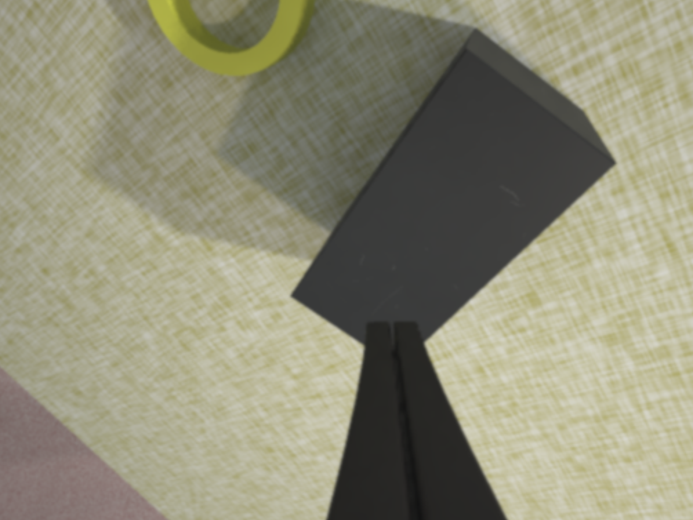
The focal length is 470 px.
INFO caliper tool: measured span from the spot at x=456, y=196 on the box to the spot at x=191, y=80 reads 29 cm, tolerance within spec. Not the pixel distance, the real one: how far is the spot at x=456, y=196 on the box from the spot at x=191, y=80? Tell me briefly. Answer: I'll go with the given 29 cm.
